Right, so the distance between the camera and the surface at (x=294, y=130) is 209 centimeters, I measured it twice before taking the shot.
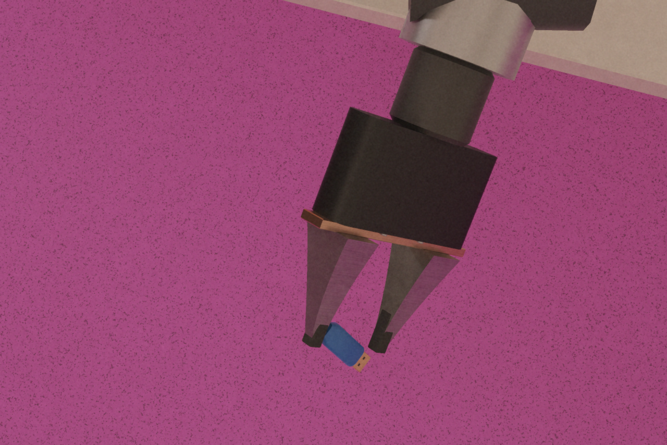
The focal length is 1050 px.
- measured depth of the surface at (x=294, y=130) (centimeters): 209
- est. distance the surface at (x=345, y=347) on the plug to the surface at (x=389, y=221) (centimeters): 10
